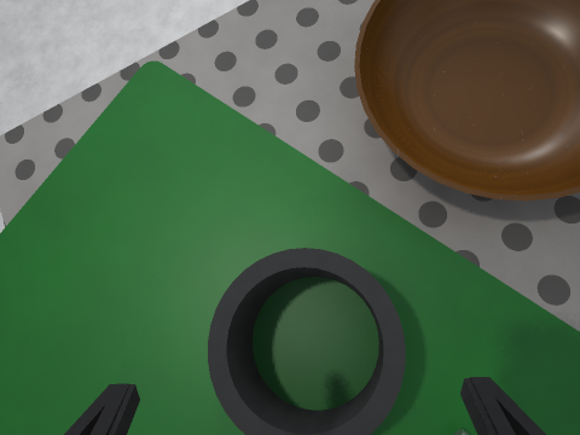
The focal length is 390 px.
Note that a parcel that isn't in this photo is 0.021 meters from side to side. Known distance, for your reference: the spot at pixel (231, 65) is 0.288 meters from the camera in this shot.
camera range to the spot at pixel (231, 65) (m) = 0.288
